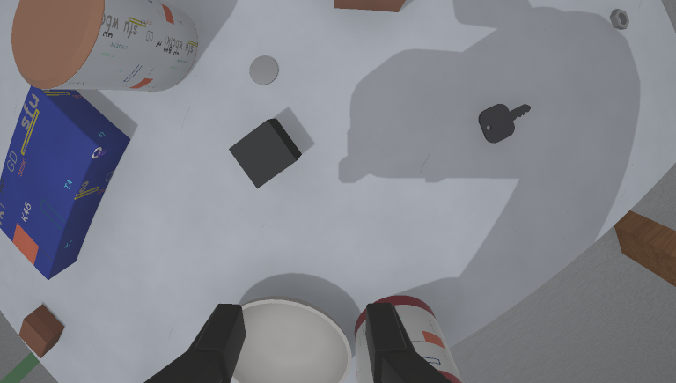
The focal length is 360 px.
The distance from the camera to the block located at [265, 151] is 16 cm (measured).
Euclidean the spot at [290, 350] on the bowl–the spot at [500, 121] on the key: 18 cm
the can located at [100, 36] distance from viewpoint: 9 cm
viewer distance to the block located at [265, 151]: 16 cm
